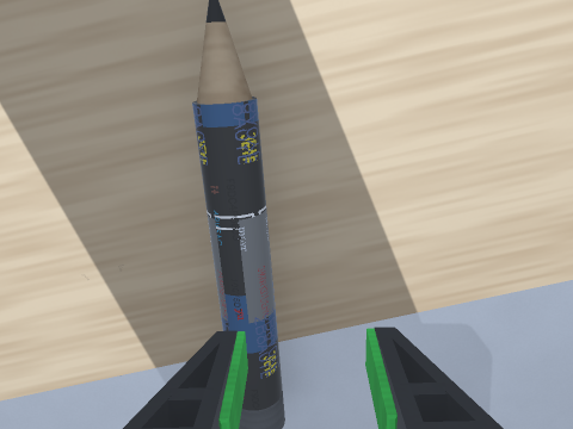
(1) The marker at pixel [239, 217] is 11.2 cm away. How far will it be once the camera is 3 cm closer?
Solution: 8.2 cm
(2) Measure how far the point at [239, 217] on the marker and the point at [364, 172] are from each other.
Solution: roughly 3.6 cm
